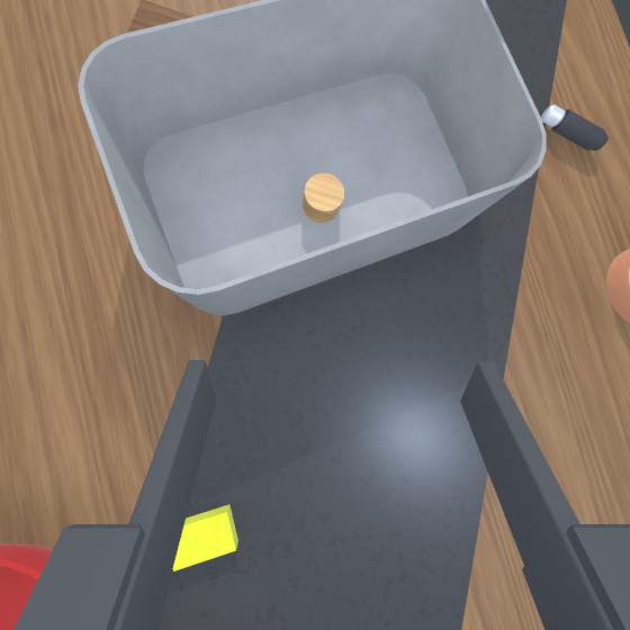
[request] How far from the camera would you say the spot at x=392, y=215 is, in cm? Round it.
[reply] 28 cm.
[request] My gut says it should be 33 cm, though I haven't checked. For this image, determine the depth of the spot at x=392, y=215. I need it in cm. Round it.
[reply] 28 cm.
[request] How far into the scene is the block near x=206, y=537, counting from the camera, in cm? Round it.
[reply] 23 cm.
